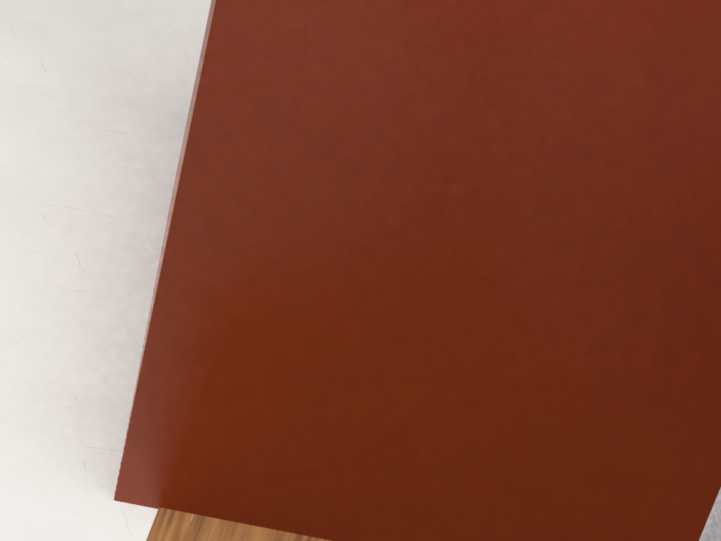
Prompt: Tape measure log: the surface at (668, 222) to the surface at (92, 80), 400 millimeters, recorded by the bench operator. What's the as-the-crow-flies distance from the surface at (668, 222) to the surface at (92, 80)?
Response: 400 millimeters

